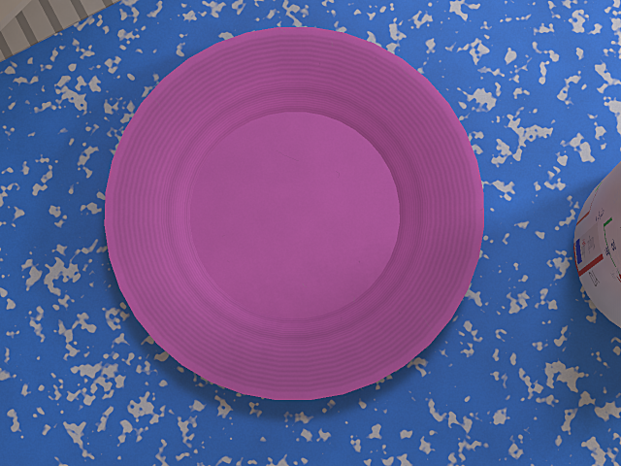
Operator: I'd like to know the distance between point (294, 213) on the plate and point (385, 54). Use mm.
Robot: 78mm
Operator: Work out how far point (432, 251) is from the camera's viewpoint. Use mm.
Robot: 573mm
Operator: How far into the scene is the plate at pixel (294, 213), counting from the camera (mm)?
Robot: 583mm
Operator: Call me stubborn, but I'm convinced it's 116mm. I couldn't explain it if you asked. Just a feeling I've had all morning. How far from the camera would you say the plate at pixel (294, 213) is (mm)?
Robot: 583mm
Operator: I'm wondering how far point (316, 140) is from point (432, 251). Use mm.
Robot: 70mm
